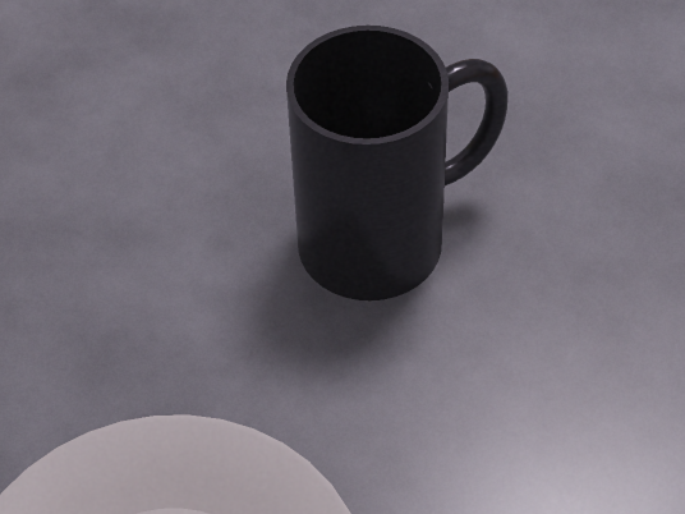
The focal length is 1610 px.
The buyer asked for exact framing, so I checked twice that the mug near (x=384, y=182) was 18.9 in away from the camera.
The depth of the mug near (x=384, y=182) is 18.9 in.
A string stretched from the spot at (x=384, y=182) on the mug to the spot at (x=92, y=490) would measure 5 in.
